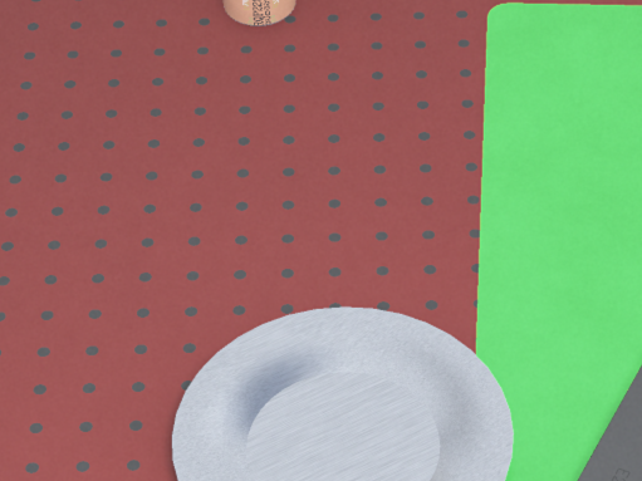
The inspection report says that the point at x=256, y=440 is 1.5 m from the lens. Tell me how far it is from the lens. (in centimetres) 150 cm.
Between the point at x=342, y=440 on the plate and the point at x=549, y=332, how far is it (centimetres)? 15 cm.
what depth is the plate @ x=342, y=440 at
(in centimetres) 150 cm.
